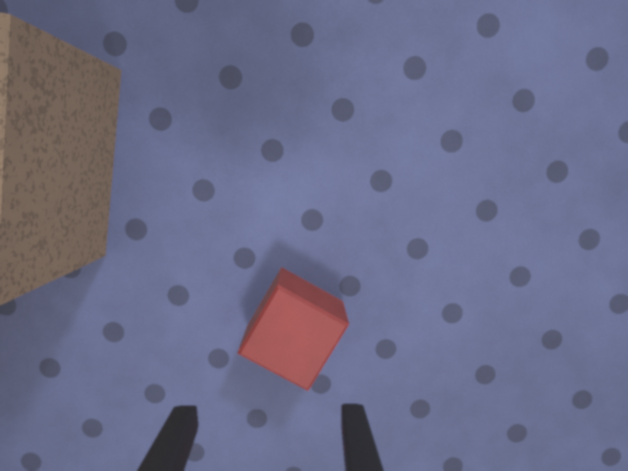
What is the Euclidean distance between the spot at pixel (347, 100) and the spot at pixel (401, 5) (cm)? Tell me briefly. They're about 5.3 cm apart.
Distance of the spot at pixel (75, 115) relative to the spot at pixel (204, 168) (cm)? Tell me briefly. About 6.5 cm.
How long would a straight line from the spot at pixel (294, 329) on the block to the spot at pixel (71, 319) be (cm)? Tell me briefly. roughly 12.8 cm
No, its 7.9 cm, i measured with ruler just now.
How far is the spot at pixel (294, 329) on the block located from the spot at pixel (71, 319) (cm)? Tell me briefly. 7.9 cm
